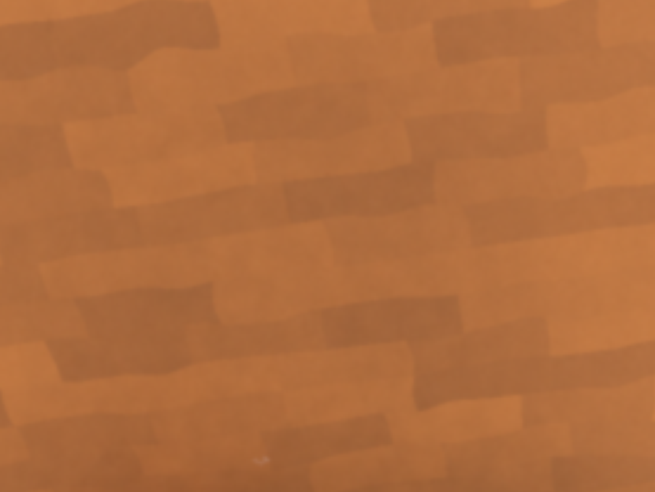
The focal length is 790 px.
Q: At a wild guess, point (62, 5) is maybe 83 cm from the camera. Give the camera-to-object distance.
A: 15.4 cm
